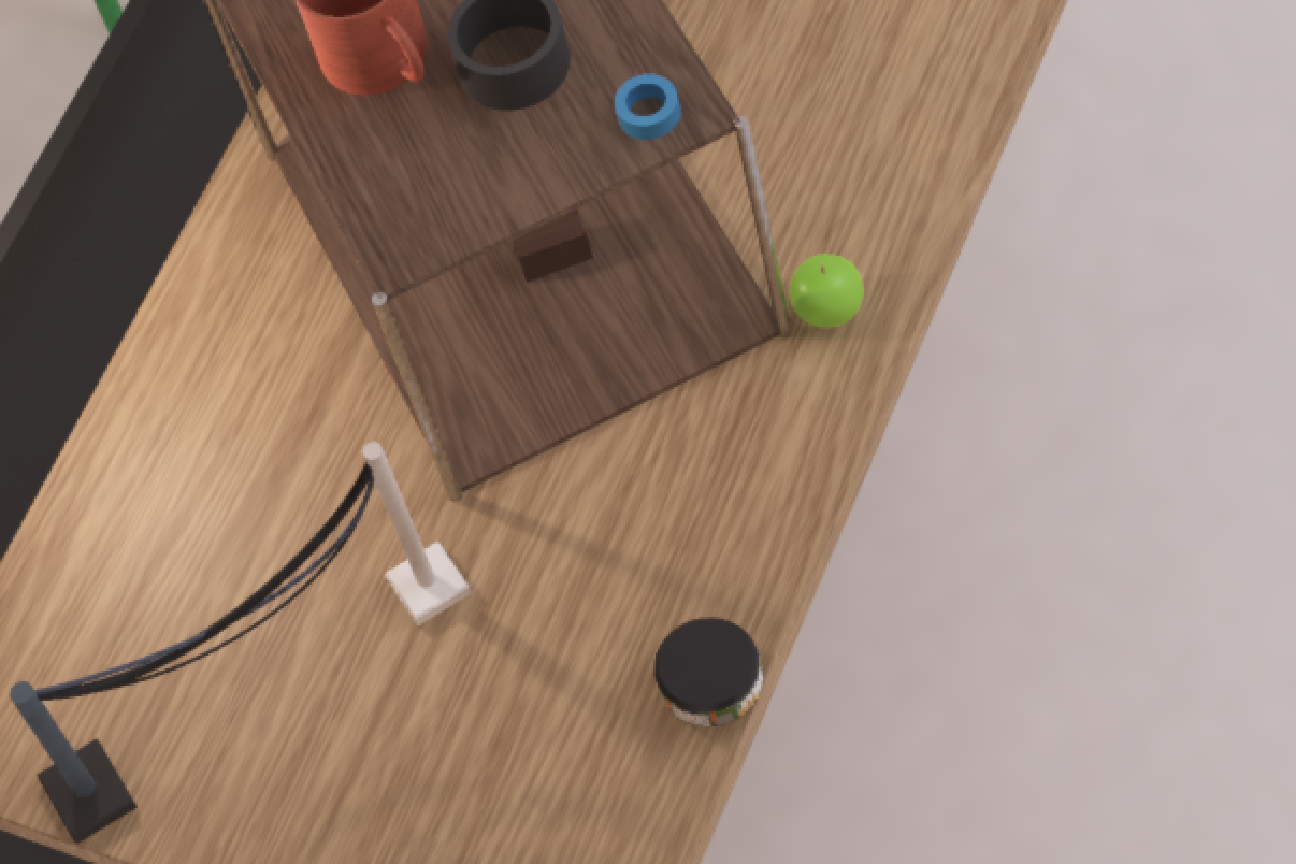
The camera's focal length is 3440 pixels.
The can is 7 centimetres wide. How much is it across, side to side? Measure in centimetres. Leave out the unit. 7
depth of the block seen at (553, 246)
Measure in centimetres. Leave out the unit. 248
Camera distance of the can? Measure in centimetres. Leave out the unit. 229
